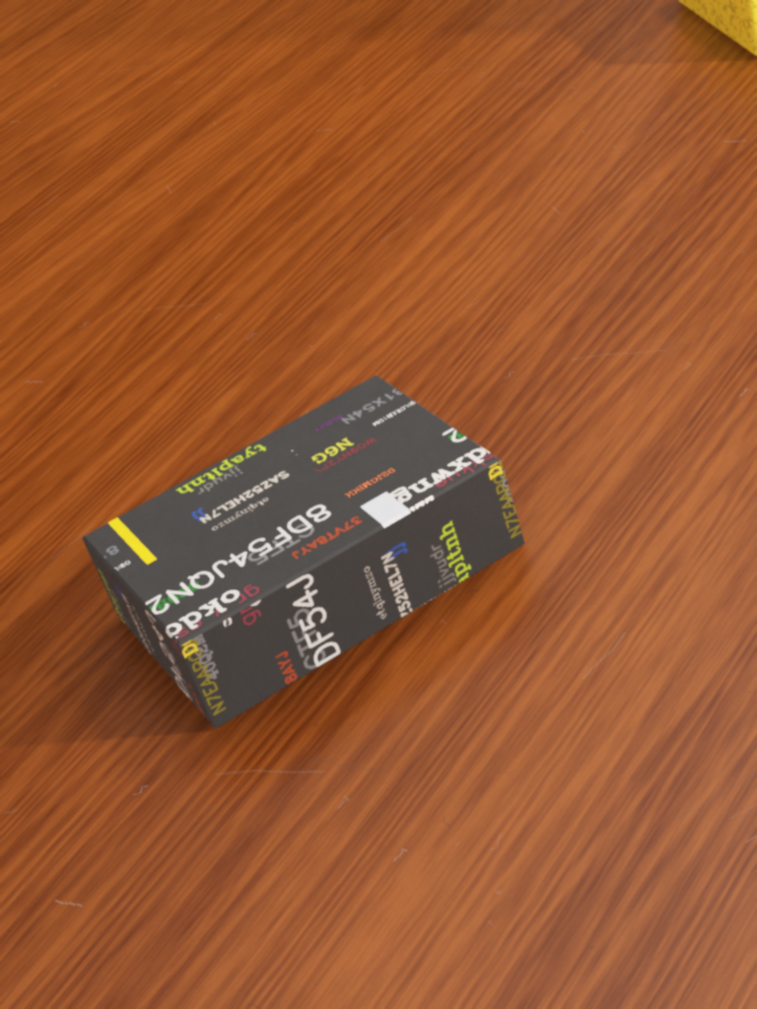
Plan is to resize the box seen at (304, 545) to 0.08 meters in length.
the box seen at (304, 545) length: 0.11 meters.
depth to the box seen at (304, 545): 0.5 meters.
